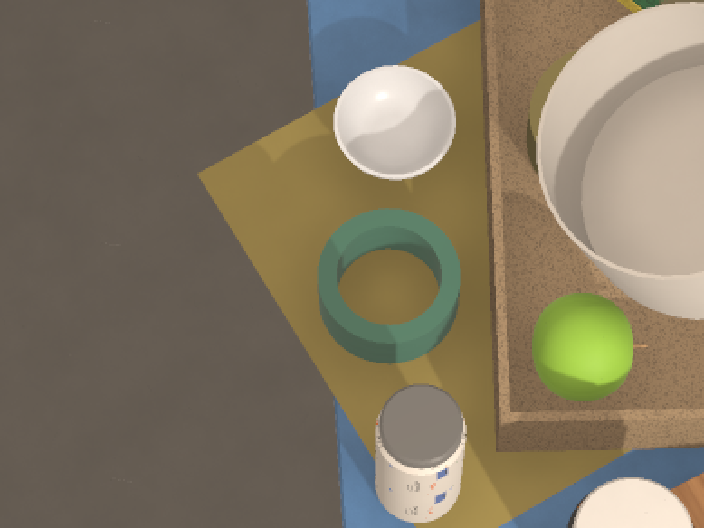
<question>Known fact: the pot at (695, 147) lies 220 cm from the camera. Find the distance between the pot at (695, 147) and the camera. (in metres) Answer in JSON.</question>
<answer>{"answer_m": 2.2}</answer>
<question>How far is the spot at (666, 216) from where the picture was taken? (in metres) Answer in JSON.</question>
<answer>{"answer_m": 2.19}</answer>
